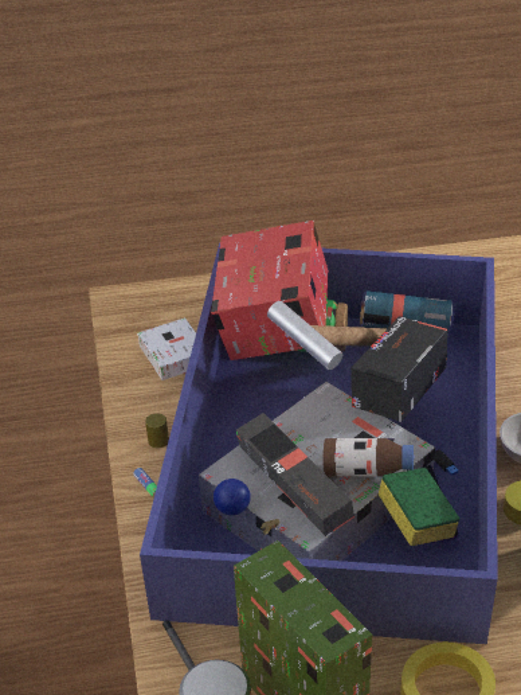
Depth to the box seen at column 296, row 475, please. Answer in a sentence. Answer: The box seen at column 296, row 475 sits about 1.46 m away.
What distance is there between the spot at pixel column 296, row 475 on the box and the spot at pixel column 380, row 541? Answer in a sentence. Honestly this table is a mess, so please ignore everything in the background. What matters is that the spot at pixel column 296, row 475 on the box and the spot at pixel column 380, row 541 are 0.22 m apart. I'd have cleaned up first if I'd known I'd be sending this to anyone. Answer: I get 0.22 m.
